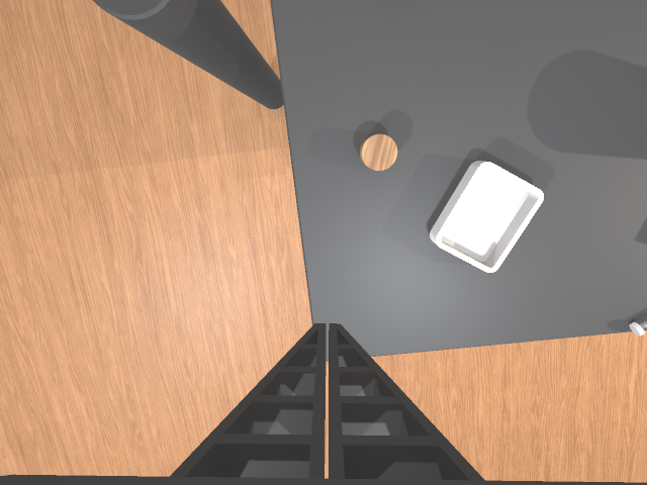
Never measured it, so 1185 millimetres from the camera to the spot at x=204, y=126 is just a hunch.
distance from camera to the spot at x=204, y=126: 1306 millimetres
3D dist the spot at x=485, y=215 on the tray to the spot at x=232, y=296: 1168 millimetres
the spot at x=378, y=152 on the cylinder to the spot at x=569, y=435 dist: 1721 millimetres
